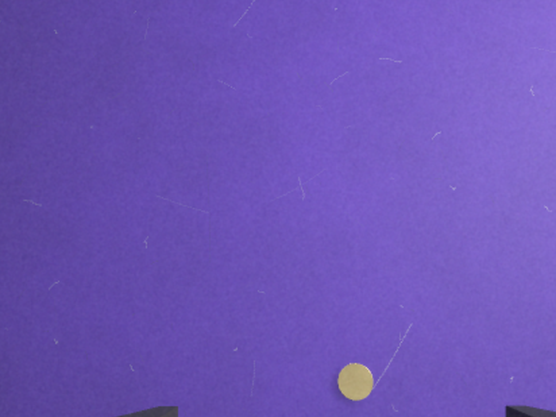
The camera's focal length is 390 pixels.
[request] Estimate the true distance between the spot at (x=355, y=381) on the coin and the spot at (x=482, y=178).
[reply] 17.2 centimetres
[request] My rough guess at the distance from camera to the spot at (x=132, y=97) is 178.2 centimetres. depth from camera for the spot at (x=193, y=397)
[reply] 27.5 centimetres
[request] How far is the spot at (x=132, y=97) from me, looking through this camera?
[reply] 36.6 centimetres
